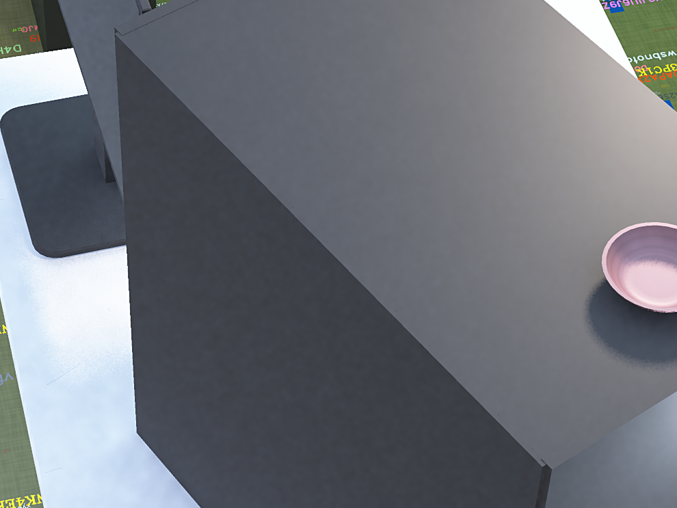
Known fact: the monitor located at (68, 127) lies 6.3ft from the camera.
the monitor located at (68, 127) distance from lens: 6.3ft
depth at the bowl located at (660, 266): 4.2ft
